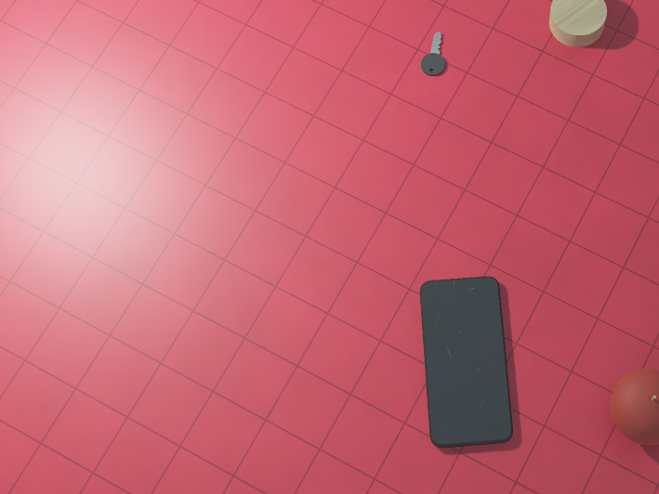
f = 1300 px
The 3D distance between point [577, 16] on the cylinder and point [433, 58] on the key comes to 142 mm.
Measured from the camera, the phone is 1123 mm away.
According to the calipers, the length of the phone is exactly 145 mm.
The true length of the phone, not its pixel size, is 145 mm.
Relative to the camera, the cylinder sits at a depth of 1225 mm.
